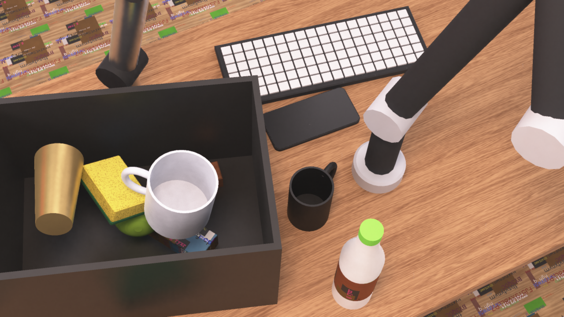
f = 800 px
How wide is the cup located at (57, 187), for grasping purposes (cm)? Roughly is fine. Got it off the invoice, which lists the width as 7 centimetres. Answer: 7 centimetres
